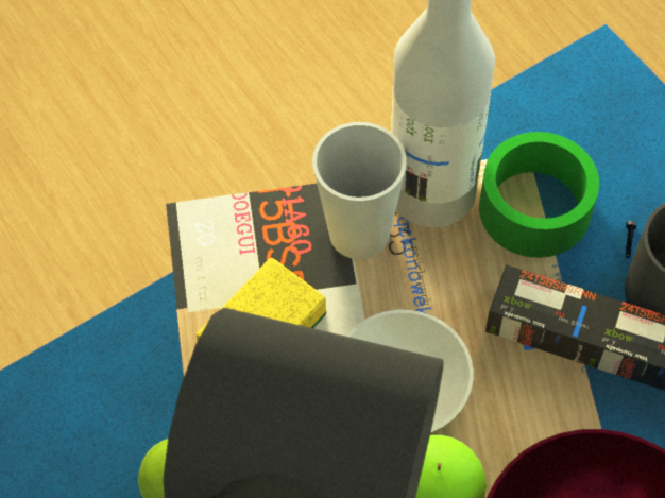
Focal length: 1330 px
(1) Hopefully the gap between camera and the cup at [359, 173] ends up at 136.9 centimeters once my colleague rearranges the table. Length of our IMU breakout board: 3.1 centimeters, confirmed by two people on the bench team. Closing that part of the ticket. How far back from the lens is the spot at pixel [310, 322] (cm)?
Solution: 108.4 centimeters.
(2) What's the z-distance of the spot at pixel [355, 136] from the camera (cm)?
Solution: 107.4 centimeters.
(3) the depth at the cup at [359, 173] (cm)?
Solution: 111.3 centimeters.
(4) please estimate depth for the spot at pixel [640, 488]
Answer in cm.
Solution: 100.1 centimeters.
